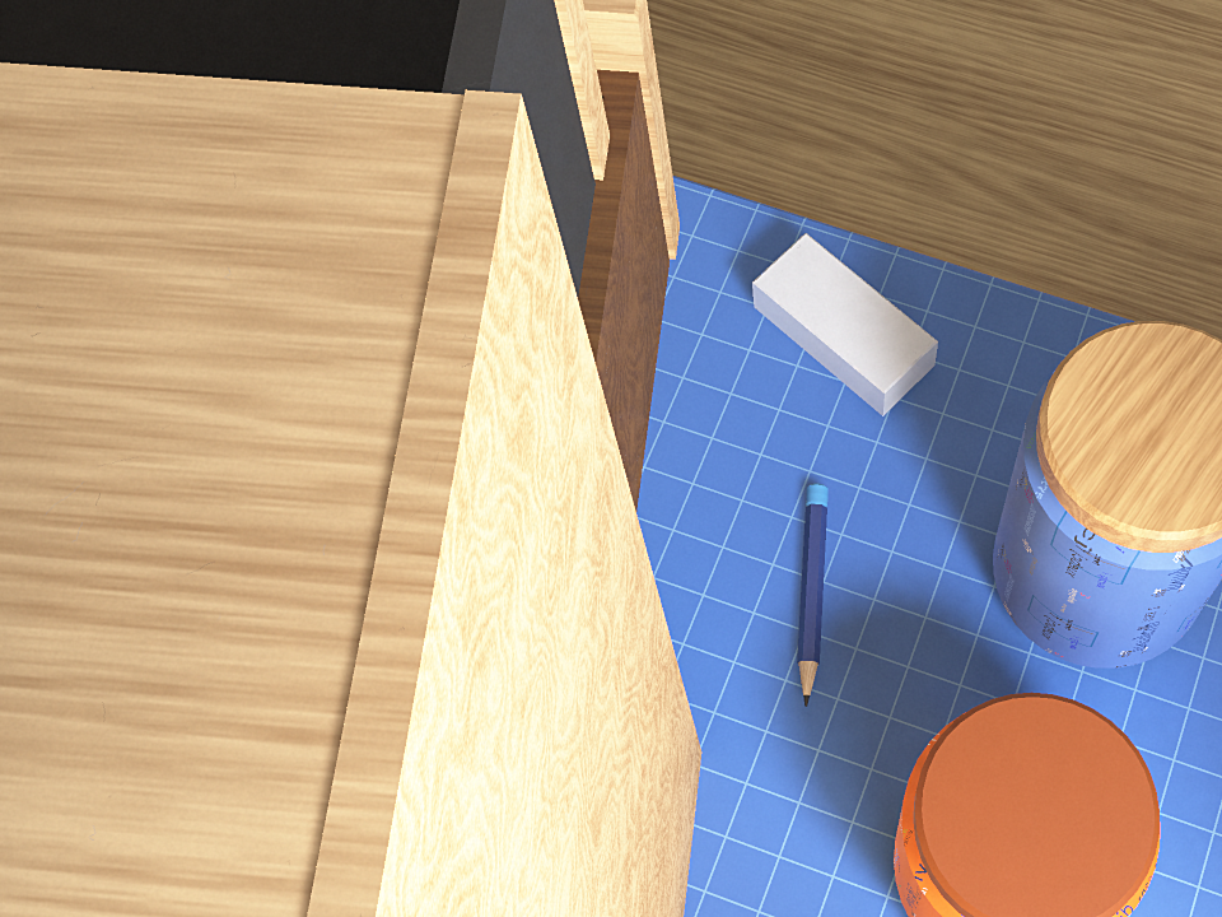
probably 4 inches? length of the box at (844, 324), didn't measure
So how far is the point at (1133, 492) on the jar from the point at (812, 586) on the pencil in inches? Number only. 6.3
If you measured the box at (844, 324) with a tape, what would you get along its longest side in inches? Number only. 2.9
